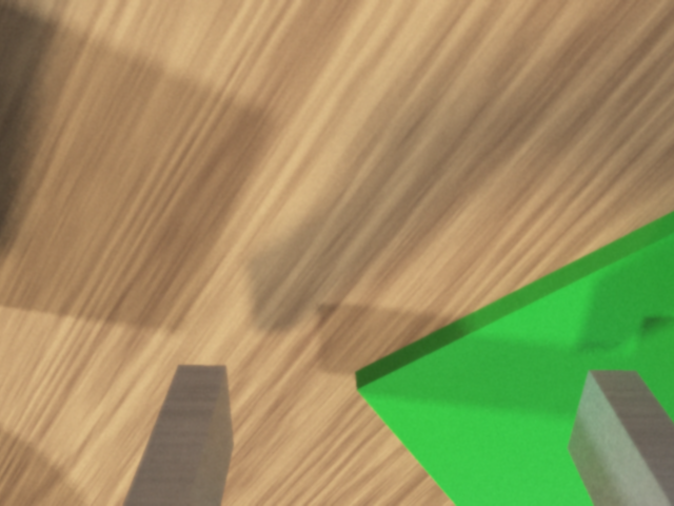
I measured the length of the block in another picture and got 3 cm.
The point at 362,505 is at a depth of 16 cm.
